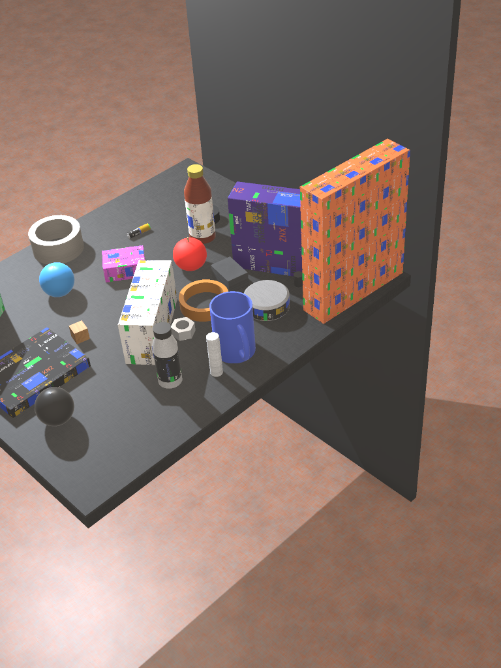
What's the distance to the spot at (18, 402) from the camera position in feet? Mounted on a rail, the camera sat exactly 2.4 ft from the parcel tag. 5.4 ft, roughly.
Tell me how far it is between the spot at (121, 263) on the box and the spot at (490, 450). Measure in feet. ~3.7 ft
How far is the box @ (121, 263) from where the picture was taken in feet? I'd estimate 6.2 ft.
